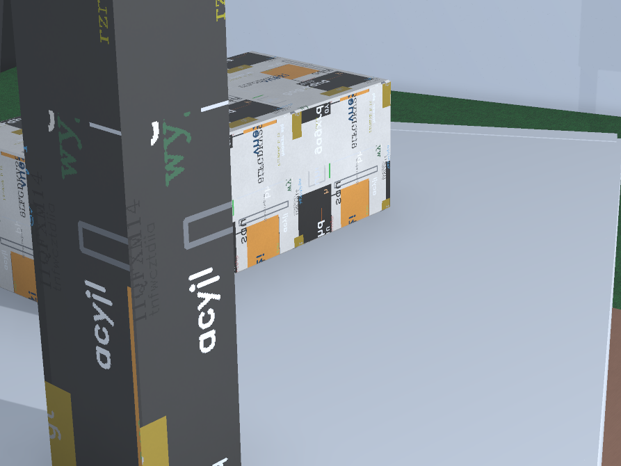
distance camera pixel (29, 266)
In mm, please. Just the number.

573

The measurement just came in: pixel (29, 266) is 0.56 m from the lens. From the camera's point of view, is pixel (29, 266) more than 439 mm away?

yes

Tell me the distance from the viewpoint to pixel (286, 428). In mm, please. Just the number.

469

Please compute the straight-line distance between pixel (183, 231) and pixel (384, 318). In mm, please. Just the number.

169

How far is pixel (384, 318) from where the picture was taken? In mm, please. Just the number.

547

